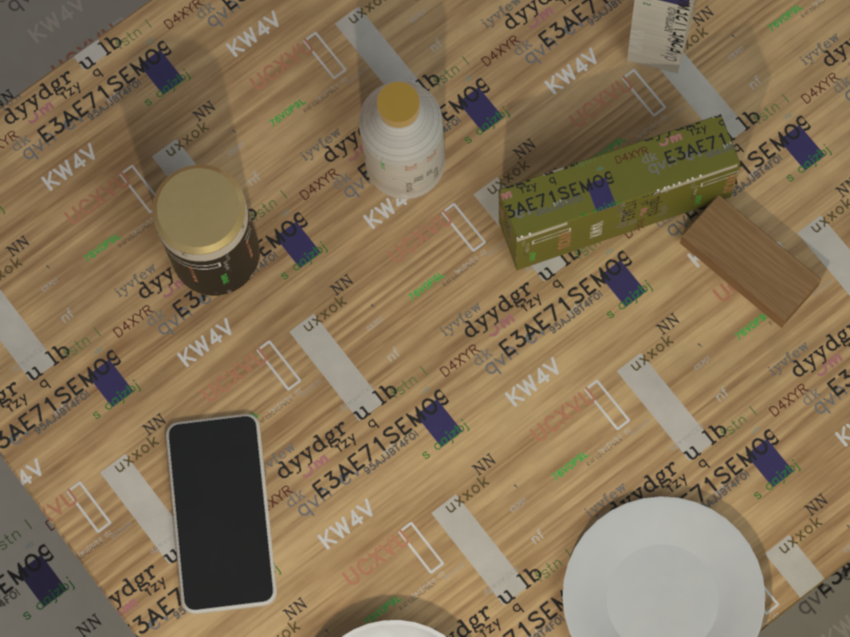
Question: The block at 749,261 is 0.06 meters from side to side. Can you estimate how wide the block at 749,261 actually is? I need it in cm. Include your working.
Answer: Actual size = 6.0 cm (from the question)
So the width is 6.0 cm.
